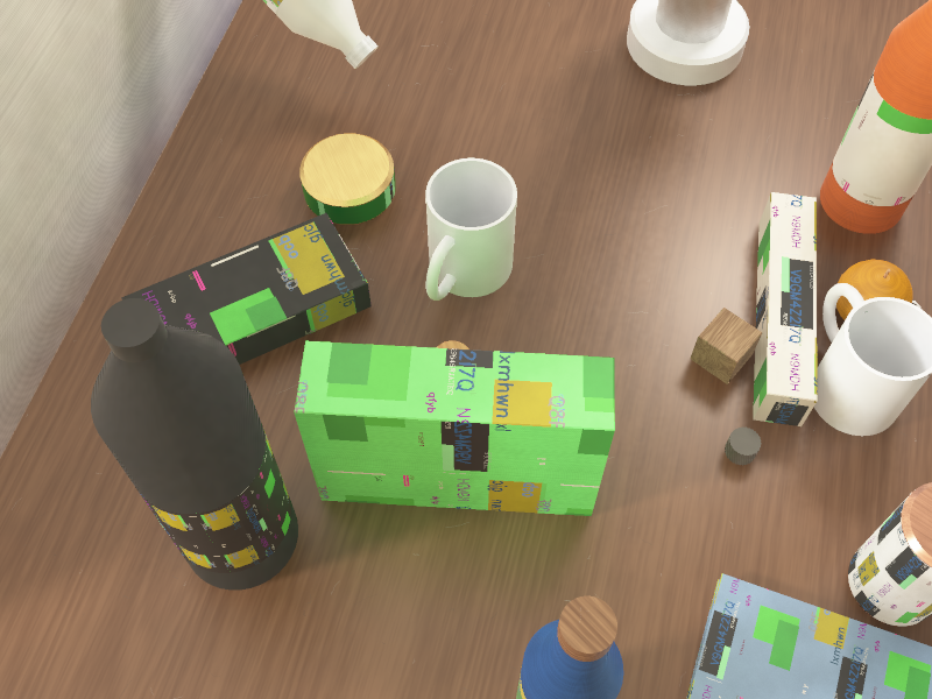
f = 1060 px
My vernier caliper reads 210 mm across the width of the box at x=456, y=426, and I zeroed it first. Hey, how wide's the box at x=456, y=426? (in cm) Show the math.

Real size ≈ 21.0 cm, as given
No estimate is needed, so the answer is 21.0 cm.
